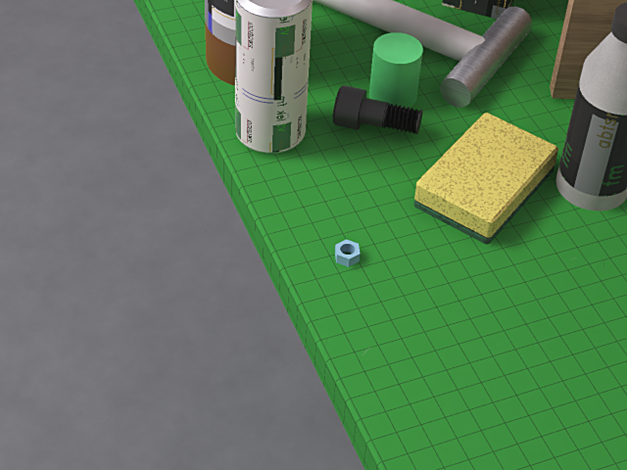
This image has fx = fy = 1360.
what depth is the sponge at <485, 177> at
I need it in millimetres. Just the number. 971
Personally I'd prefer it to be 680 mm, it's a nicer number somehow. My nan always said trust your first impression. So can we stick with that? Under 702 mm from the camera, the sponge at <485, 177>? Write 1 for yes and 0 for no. 0
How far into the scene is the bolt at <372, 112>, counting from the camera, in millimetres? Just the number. 1019
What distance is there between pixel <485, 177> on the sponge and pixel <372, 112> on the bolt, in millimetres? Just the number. 105
